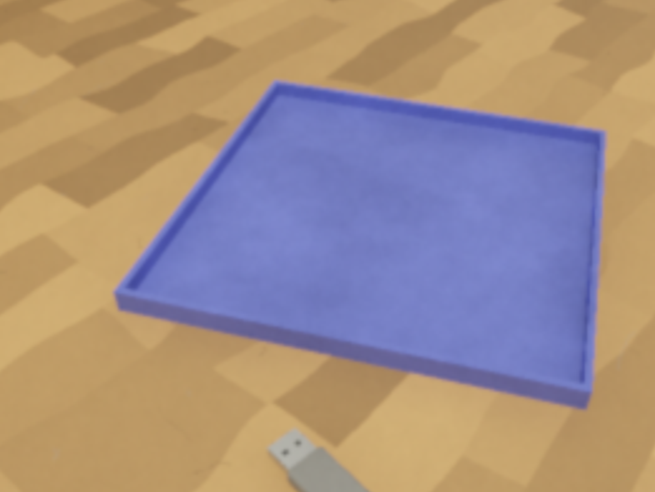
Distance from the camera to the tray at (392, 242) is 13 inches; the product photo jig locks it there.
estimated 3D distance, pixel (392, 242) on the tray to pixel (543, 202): 3 inches
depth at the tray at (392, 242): 13 inches
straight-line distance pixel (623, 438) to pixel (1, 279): 10 inches
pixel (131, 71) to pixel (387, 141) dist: 7 inches
